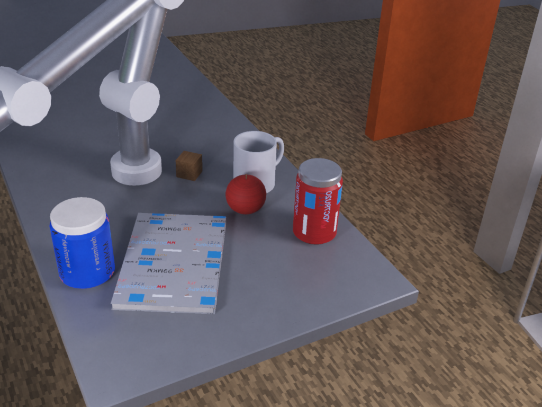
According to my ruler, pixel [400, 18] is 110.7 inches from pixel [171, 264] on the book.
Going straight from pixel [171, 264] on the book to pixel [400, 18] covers 110.7 inches.
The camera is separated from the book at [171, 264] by 61.2 inches.
